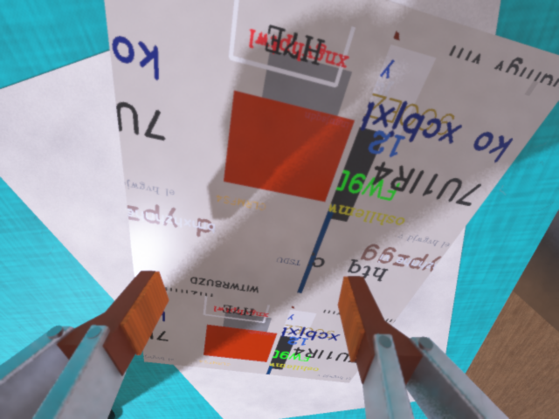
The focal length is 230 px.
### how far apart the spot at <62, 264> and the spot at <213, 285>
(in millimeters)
106 millimeters

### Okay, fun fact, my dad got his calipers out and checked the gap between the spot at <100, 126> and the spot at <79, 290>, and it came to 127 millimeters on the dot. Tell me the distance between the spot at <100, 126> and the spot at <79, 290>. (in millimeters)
127 millimeters

